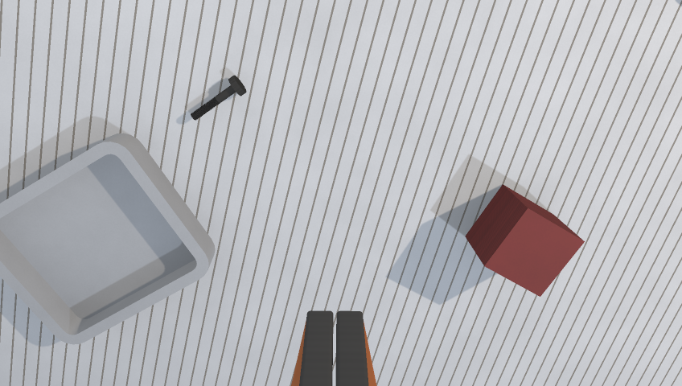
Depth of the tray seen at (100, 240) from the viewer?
About 33.3 cm.
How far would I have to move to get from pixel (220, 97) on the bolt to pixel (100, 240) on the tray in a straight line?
Estimated: 12.6 cm.
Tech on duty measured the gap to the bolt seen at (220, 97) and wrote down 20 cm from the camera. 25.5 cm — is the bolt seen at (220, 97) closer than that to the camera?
Yes
